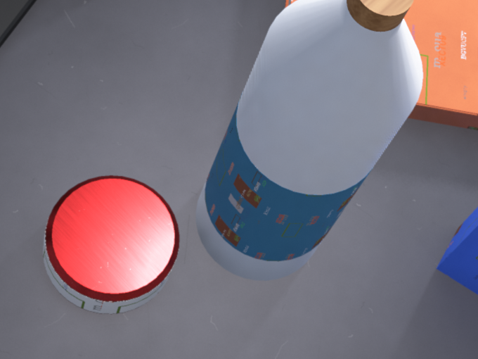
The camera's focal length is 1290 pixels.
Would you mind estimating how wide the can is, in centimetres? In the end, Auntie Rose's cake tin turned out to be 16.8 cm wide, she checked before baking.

~8.4 cm

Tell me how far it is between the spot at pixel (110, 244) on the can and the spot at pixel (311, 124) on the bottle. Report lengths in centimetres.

~21.6 cm

